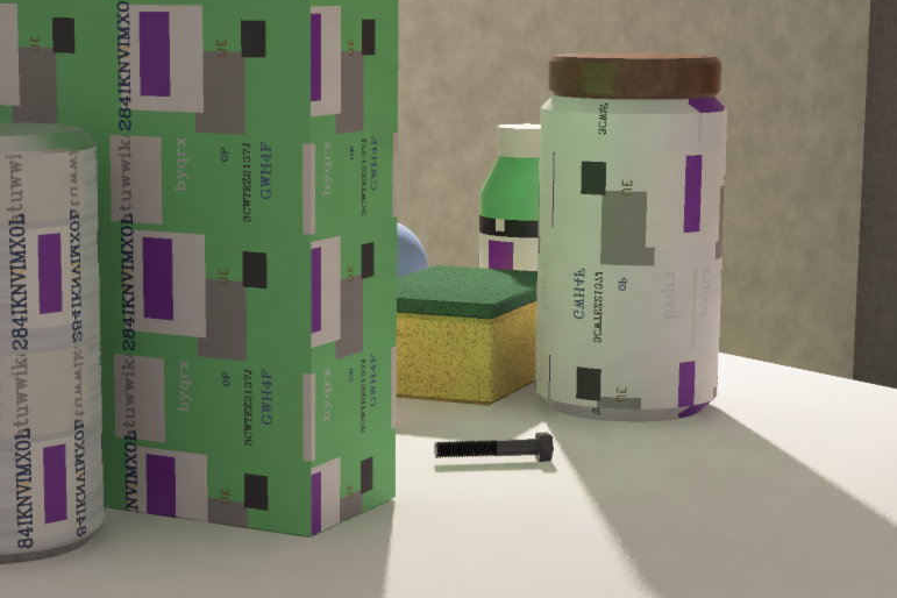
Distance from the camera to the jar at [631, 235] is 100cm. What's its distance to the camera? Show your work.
Distance = 100.0 cm (from the question)
There's nothing to calculate: the depth is 100.0 cm.
